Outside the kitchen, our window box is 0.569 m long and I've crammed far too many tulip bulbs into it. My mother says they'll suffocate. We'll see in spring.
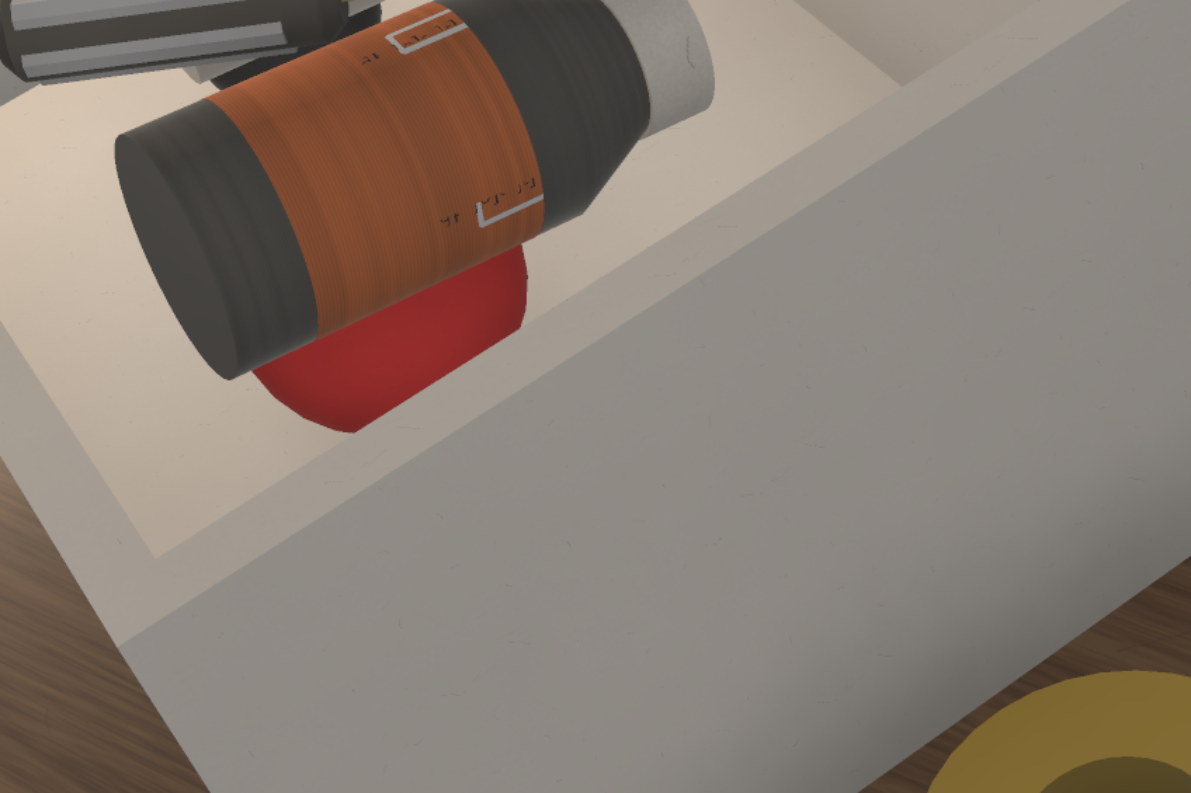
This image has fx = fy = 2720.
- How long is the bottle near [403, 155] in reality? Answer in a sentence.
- The longest visible dimension of the bottle near [403, 155] is 0.104 m.
